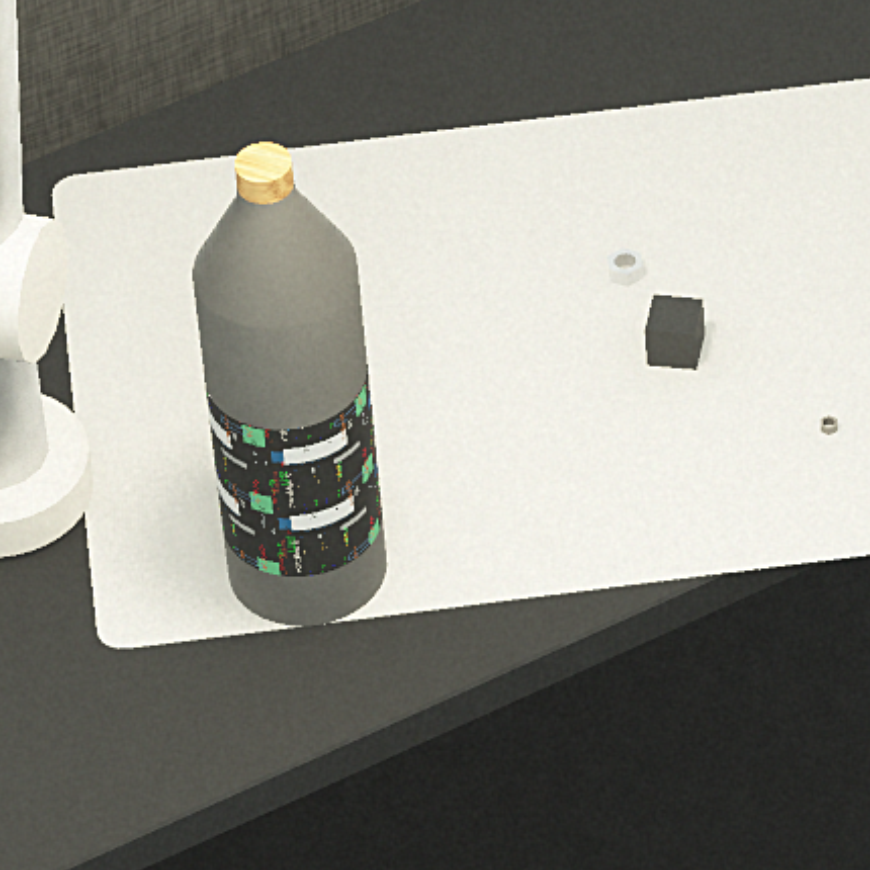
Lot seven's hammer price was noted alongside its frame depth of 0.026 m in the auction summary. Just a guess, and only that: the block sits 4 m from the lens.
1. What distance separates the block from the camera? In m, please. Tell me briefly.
Along the camera's viewing axis, the block is 4.17 m out.
